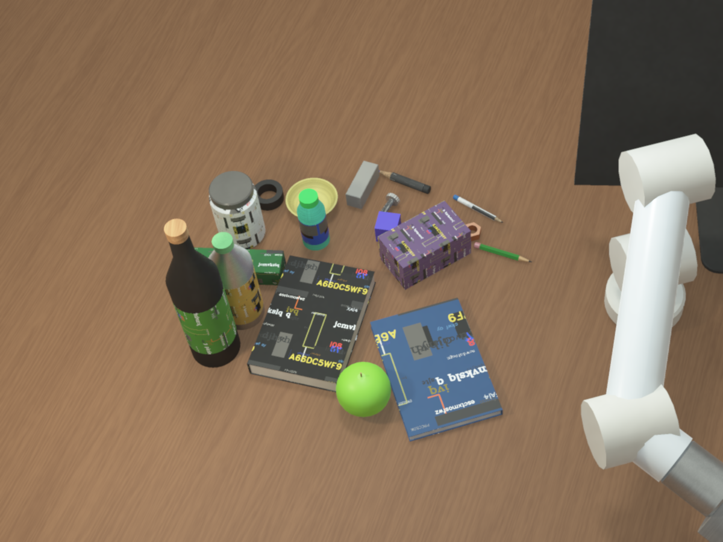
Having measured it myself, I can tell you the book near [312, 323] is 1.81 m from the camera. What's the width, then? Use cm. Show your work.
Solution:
Distance from the camera ~ 181.0 cm (as stated)
Endpoints: (269, 307), (357, 337)
Size in the image = sqrt((357 - 269)**2 + (337 - 307)**2) = 93 px
Focal length ~ 1190 px
Actual size = distance from the camera * size in the image / focal length = 181.0 * 93 / 1190 = 14.1 cm
